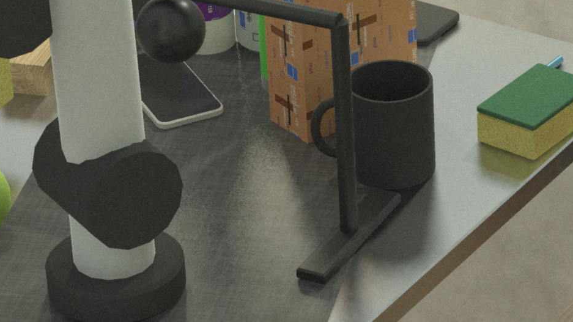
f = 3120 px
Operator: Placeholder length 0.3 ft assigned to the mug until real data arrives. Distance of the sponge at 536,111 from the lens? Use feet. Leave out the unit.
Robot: 10.1
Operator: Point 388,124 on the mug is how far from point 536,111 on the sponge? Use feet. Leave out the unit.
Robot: 0.5
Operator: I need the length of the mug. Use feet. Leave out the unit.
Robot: 0.4
